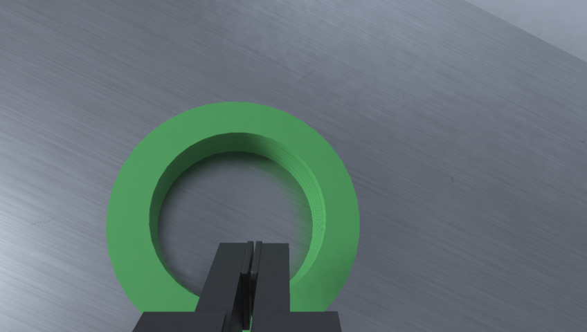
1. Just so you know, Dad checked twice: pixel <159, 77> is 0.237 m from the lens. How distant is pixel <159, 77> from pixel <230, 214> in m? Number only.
0.102
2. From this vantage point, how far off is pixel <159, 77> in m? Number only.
0.237
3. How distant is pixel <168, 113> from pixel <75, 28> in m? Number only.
0.085
